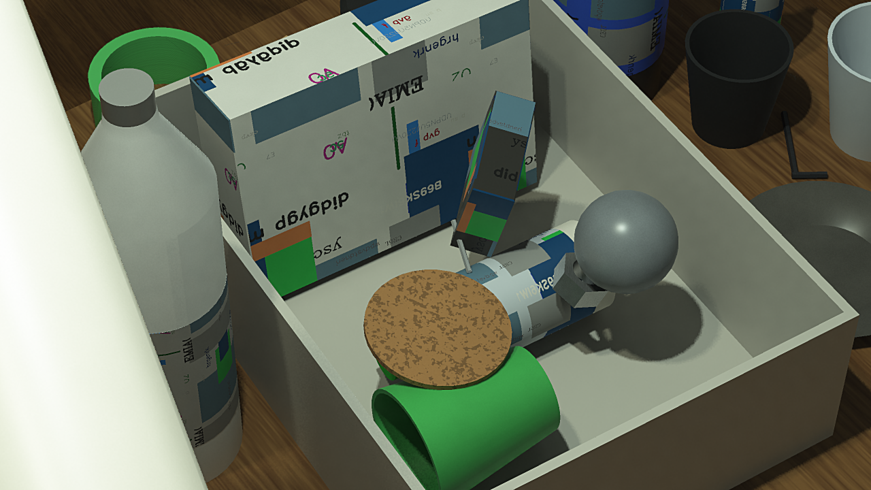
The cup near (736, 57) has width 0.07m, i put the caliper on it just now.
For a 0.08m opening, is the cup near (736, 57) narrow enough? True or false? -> true
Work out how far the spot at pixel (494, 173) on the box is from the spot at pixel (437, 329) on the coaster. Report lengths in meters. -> about 0.11m
